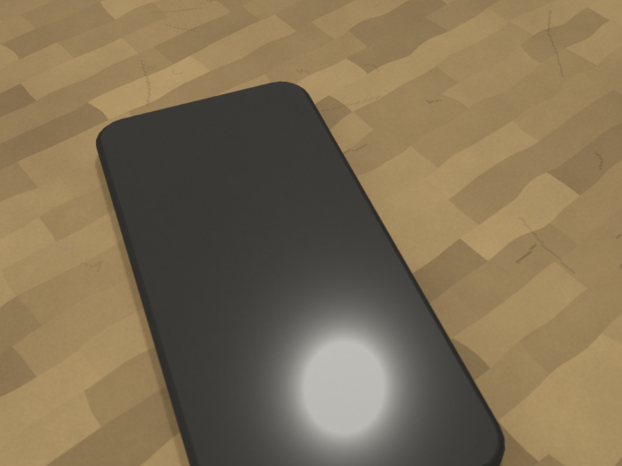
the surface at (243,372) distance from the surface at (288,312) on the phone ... 0.8 in.
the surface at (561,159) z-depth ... 9.8 in.
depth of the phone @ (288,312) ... 7.9 in.
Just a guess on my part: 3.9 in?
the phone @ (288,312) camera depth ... 7.9 in.
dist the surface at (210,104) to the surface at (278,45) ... 1.9 in.
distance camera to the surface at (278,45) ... 11.2 in.
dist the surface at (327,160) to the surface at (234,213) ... 1.3 in.
